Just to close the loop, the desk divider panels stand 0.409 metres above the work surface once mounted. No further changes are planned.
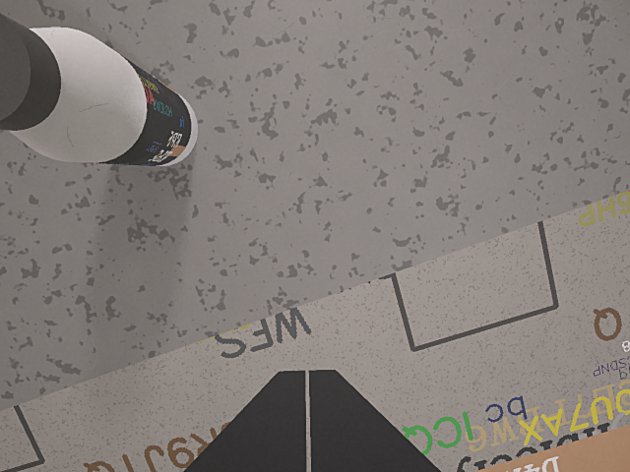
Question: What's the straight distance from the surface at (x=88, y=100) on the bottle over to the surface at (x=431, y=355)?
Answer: 0.245 metres.

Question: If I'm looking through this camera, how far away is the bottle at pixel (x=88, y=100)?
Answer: 0.123 metres.

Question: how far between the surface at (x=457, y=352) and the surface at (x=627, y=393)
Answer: 0.133 metres.

